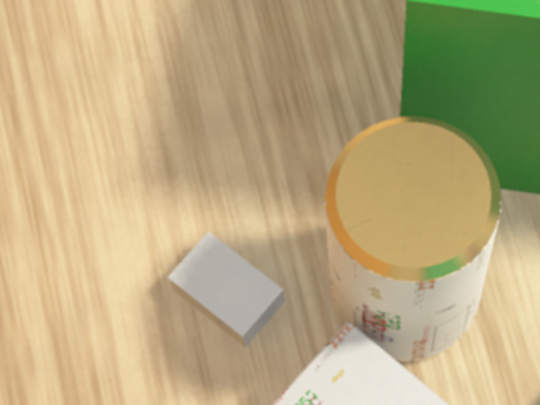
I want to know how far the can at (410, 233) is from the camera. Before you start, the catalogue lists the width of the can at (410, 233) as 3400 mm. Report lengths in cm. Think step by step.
3400 mm can't be right, so I'll go by the picture.
True size ≈ 6.4 cm
Edges: (326, 218), (489, 257)
Size in pixels = √((489 - 326)² + (257 - 218)²) = 168 px
Focal length ≈ 1610 px
Distance from the camera = focal length × true size / size in pixels = 1610 × 6.4 / 168 = 61.3 cm
